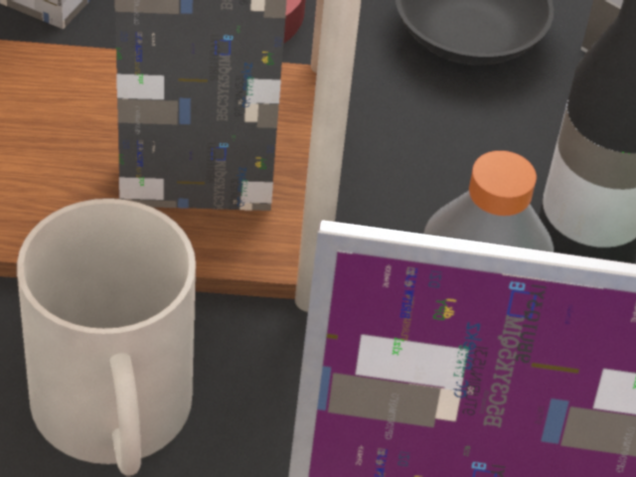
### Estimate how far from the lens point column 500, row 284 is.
70.6 centimetres

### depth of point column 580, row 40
111.8 centimetres

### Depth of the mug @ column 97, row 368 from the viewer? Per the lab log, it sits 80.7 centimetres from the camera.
80.7 centimetres

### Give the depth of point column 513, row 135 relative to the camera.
104.8 centimetres

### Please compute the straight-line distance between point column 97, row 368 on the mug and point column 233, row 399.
11.3 centimetres

